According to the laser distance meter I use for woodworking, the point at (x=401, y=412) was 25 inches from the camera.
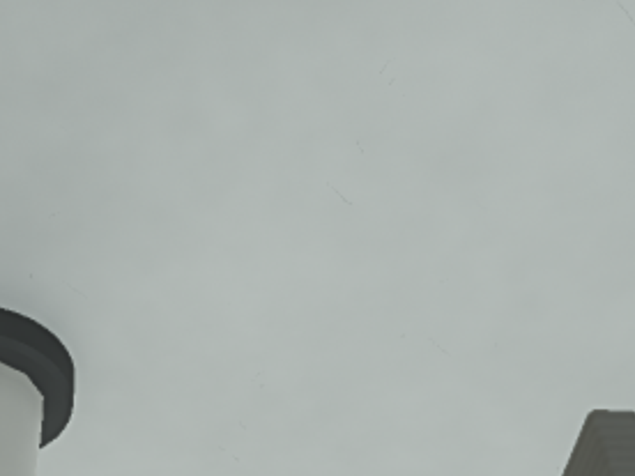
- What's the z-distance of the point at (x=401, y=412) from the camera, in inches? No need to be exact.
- 25 inches
